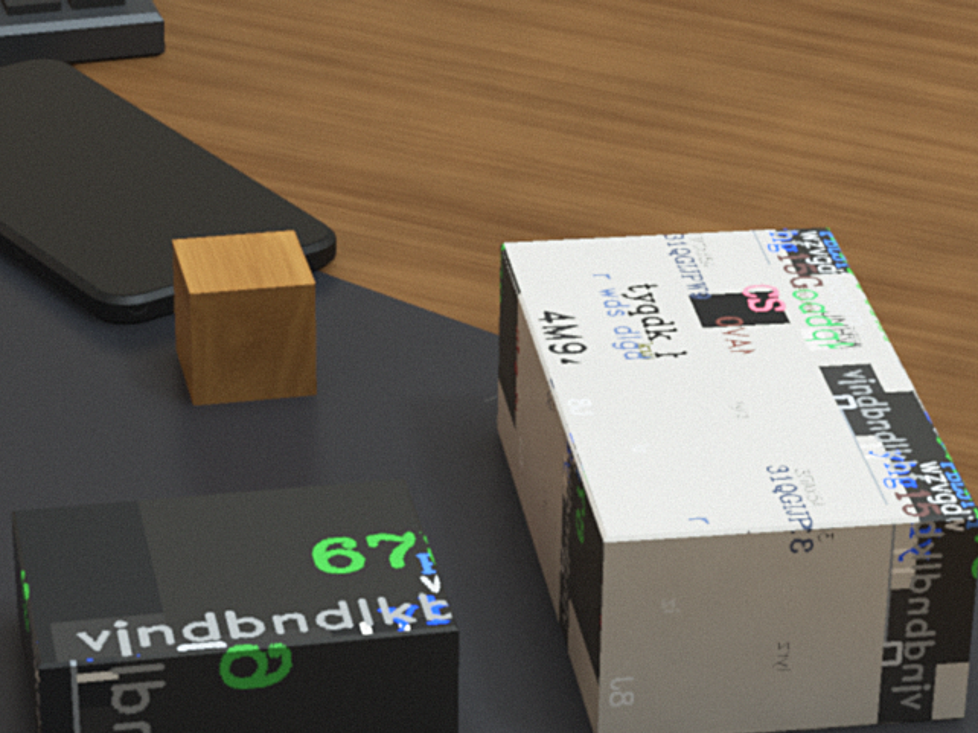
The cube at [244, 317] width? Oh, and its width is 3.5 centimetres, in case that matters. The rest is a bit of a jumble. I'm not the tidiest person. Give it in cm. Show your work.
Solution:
True span ≈ 3.5 cm, as given
There's nothing to calculate: the width is 3.5 cm.
